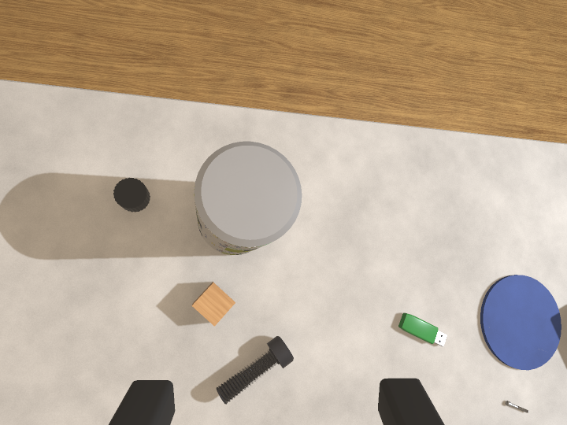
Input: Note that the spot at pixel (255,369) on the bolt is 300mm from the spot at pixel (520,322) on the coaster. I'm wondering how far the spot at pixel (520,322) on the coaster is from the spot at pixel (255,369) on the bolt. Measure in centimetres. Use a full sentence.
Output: The distance from the spot at pixel (255,369) on the bolt to the spot at pixel (520,322) on the coaster is 30 cm.
